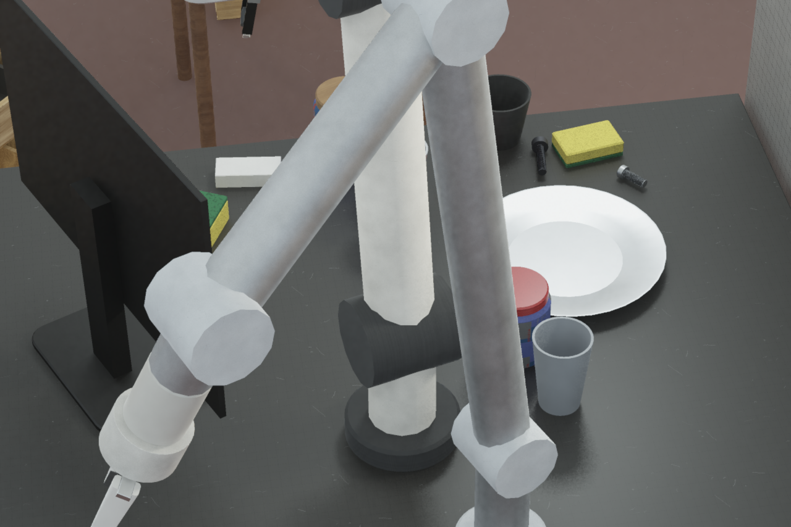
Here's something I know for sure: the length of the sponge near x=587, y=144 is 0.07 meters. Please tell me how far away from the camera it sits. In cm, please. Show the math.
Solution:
Real span ≈ 7.0 cm (your figure)
Edge pixels: (555, 151), (619, 136)
Apparent span = √((619 − 555)² + (151 − 136)²) = 66 px
Focal length ≈ 2170 px
Depth = focal length × real span / apparent span = 2170 × 7.0 / 66 = 230.2 cm
